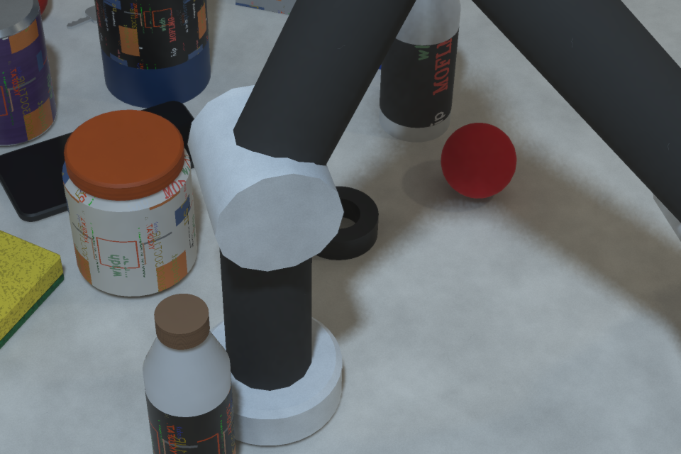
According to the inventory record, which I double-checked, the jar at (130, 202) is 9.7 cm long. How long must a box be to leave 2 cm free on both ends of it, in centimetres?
13.7 cm

